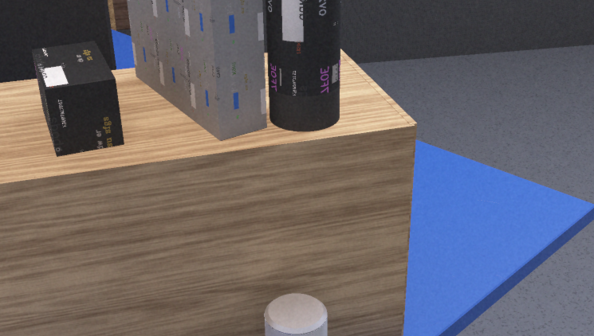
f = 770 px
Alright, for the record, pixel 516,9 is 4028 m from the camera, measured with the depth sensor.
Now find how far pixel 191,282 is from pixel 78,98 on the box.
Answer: 230 millimeters
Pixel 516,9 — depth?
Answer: That 4028 m doesn't fit this picture. I'd estimate 4028 millimeters.
